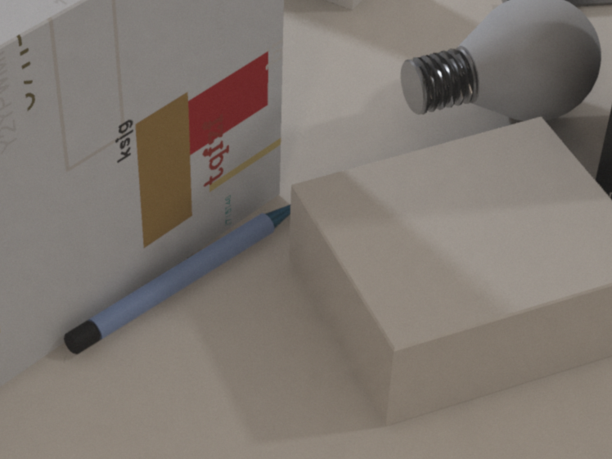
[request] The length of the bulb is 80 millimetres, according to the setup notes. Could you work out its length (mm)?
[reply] 80 millimetres
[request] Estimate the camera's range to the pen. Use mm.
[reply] 602 millimetres
